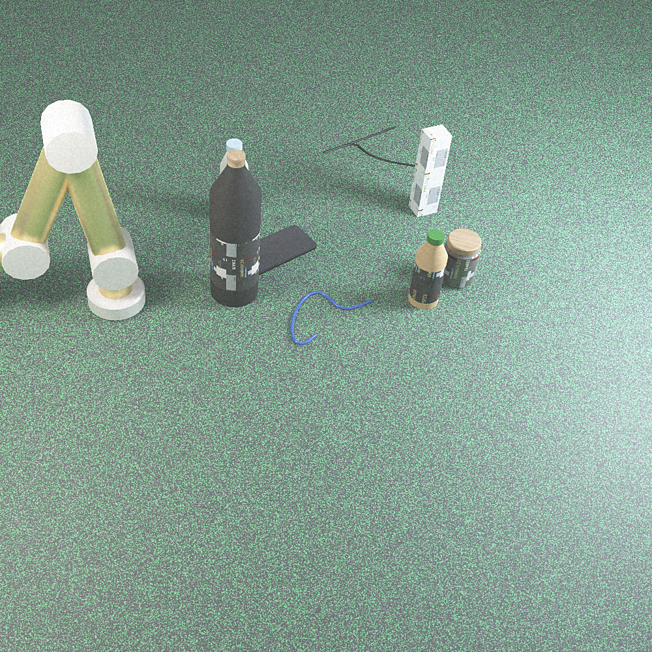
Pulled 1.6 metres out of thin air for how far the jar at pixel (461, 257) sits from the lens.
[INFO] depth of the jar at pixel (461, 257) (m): 1.88
